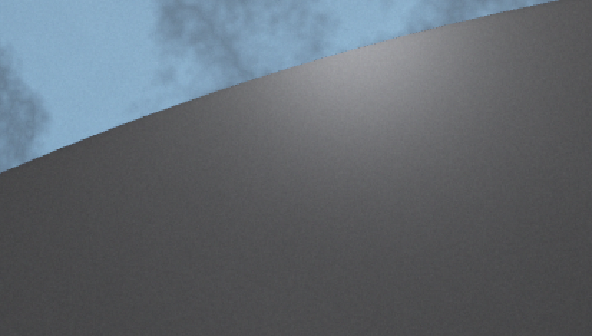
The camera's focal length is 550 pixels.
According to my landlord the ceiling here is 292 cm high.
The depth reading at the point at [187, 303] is 19.3 cm.
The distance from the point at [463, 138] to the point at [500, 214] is 3 cm.
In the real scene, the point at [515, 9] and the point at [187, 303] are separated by 15.5 cm, point to point.
